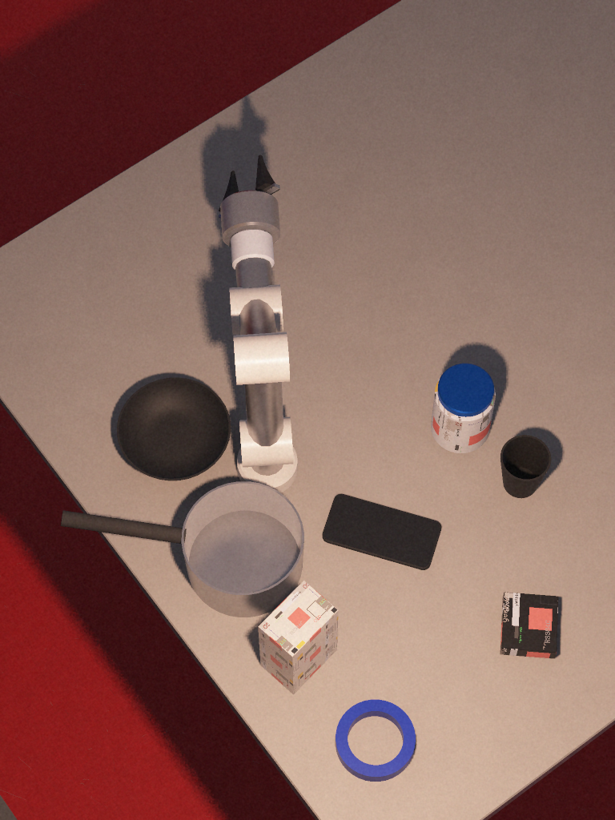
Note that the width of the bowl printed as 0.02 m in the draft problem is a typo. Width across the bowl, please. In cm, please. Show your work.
Depth ≈ 304.3 cm
Endpoints: (117, 433), (230, 425)
Apparent size = √((230 − 117)² + (433 − 425)²) = 113 px
Focal length ≈ 2100 px
Physical size = depth × apparent size ÷ focal length = 304.3 × 113 ÷ 2100 = 16.4 cm
